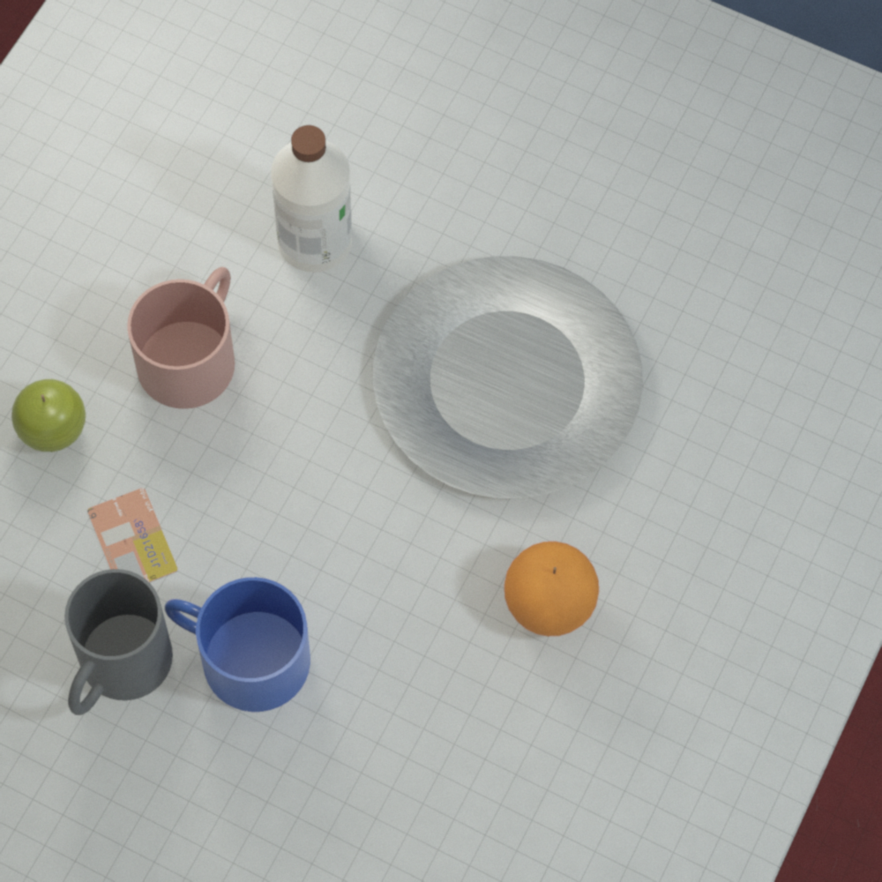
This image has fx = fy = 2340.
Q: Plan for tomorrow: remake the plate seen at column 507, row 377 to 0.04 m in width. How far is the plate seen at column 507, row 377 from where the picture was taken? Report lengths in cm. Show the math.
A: Actual span ≈ 24.2 cm
Edges: (373, 377), (642, 377)
Apparent span = 642 − 373 = 269 px
Depth = focal length × actual span / apparent span = 2340 × 24.2 / 269 = 210.5 cm
